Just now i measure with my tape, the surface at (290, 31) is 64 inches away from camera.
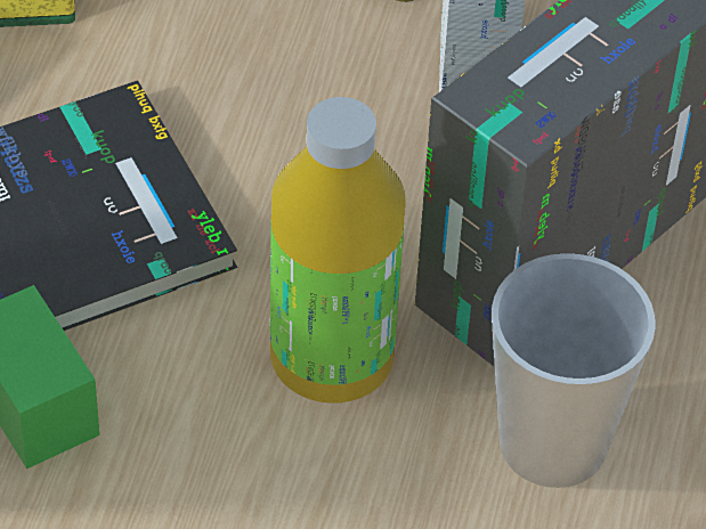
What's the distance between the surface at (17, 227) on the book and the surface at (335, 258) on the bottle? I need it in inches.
9.5

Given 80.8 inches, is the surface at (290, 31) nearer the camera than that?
yes

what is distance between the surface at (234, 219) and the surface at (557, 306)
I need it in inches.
9

